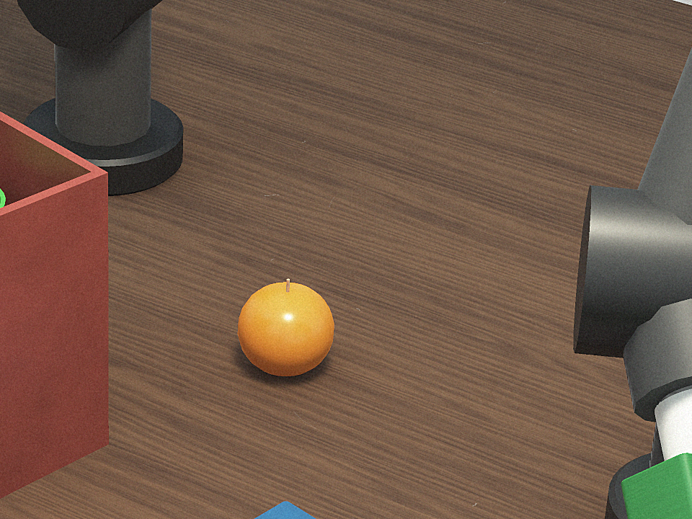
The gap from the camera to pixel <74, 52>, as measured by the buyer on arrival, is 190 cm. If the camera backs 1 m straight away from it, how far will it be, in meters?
2.9 m.

